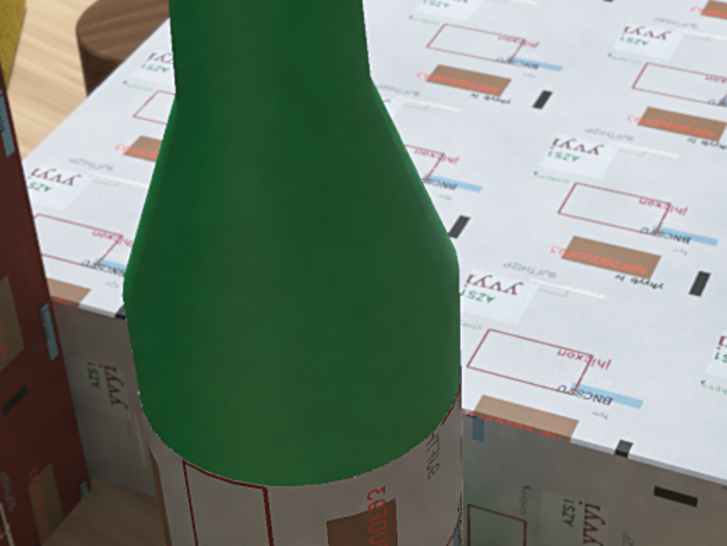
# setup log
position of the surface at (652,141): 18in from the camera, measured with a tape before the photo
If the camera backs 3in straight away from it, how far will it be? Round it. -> 21in
